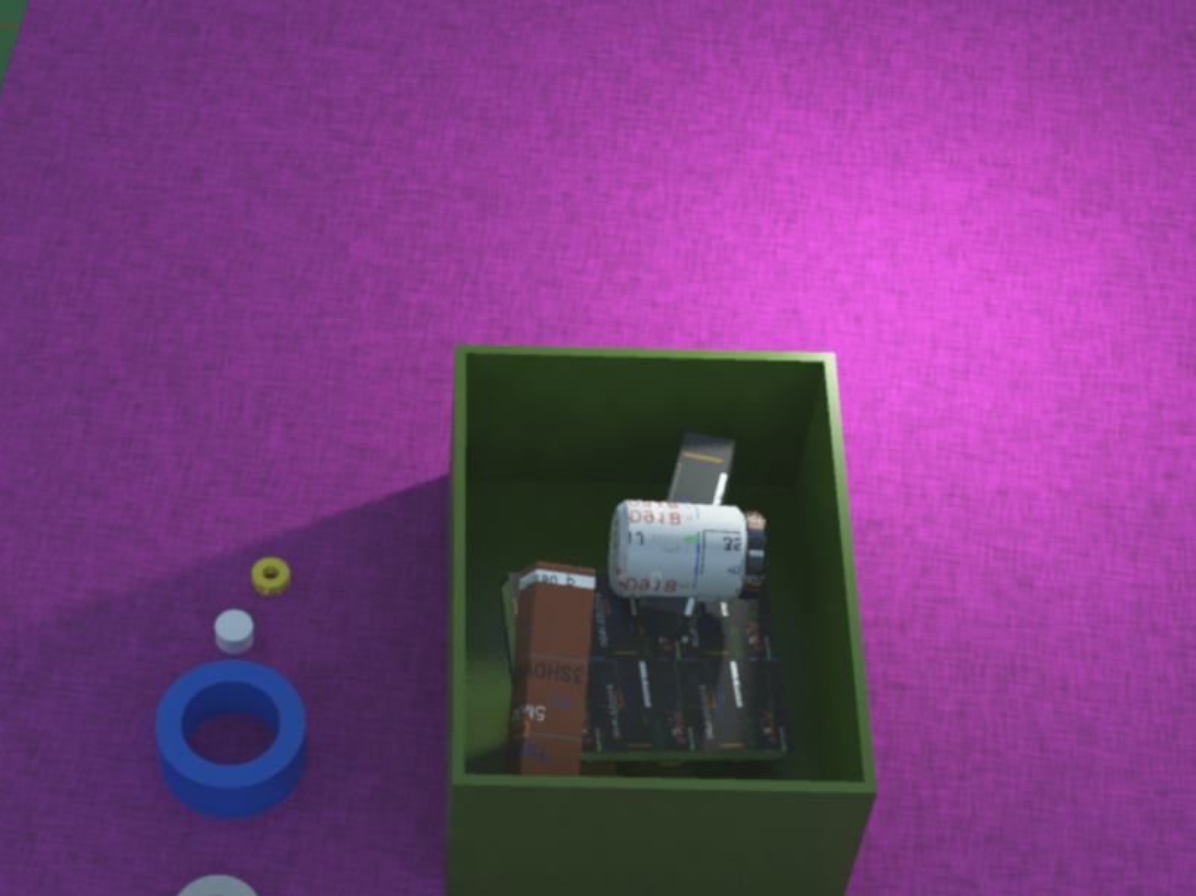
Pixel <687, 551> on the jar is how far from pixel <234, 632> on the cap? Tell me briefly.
Roughly 0.38 m in a straight line.

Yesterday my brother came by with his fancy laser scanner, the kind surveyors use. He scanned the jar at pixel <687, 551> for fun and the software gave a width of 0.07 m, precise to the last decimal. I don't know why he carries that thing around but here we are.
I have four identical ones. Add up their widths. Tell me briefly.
That would be 0.28 m.

